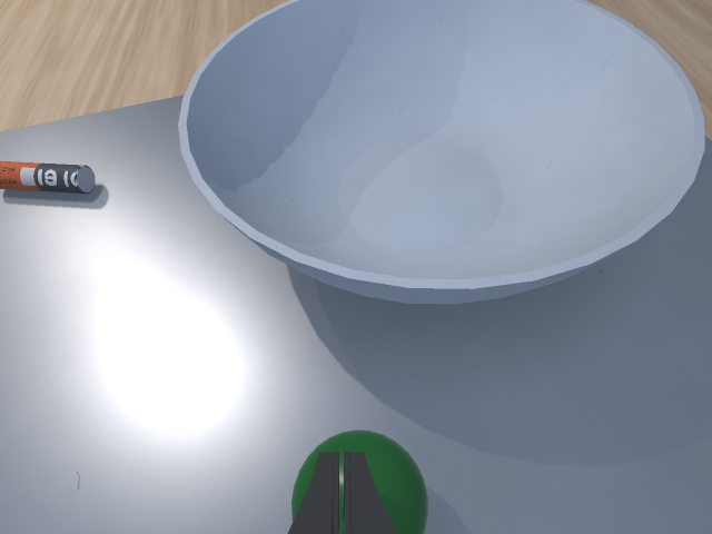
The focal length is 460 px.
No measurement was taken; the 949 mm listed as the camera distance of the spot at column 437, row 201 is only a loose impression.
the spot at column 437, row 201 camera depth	216 mm
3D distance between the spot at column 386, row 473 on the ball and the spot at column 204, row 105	153 mm
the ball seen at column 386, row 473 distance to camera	118 mm
